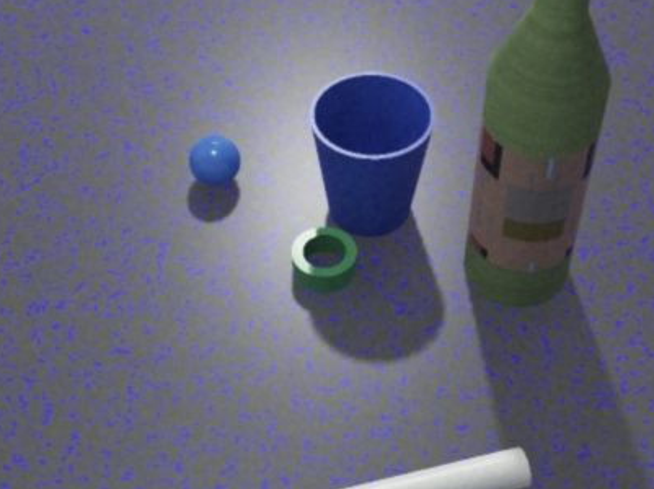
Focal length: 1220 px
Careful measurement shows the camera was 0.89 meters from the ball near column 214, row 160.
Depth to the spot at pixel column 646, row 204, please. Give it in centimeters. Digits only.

90.5

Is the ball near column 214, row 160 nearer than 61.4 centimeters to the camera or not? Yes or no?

no

